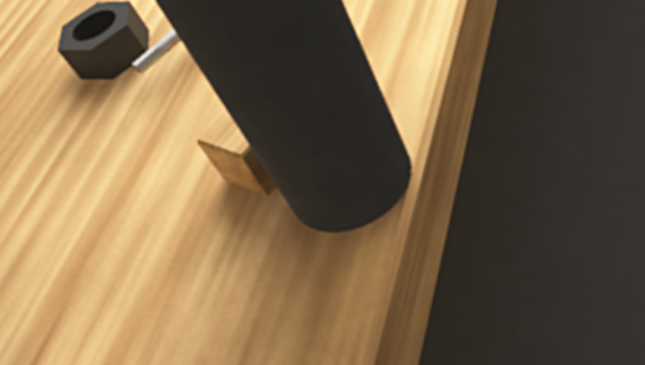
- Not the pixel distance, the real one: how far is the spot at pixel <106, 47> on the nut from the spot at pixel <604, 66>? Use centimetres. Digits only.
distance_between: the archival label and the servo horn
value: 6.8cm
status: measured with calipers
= 96.8
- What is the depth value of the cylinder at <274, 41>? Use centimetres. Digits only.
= 14.8
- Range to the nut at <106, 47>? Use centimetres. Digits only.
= 26.9
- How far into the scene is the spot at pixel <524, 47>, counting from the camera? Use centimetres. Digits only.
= 118.4
